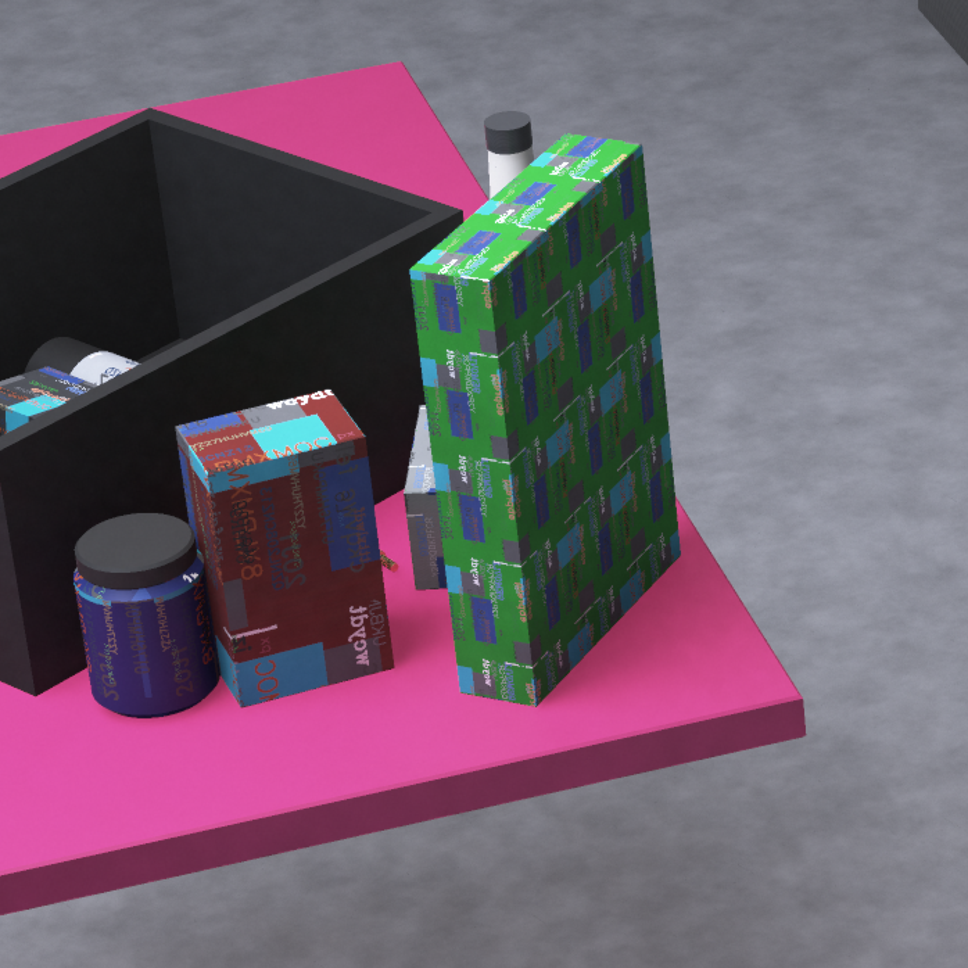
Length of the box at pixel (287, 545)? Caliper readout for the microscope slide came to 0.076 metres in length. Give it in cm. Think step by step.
Depth ≈ 312.6 cm
Edge pixels: (261, 406), (320, 687)
Apparent size = √((320 - 261)² + (687 - 406)²) = 287 px
Focal length ≈ 5140 px
Actual size = depth × apparent size / focal length = 312.6 × 287 / 5140 = 17.5 cm
